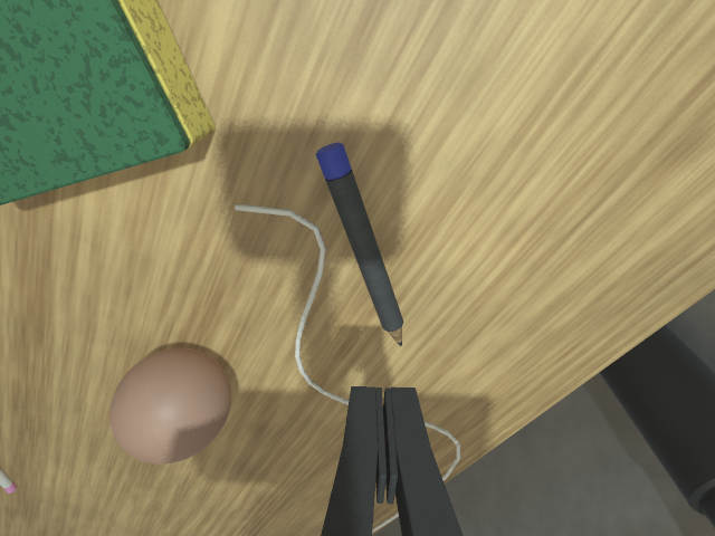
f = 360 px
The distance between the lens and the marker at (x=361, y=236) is 17.8cm.
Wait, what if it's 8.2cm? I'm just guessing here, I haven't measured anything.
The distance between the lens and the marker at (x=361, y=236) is 17.8cm.
